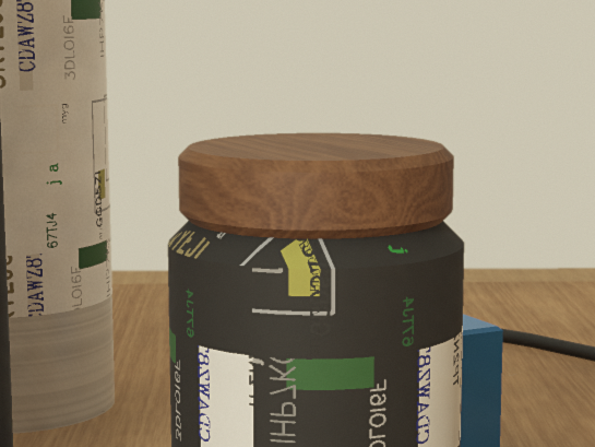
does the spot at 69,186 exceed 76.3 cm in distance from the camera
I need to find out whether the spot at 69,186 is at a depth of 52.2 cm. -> No.
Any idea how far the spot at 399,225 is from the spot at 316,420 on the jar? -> That's roughly 4.1 cm.
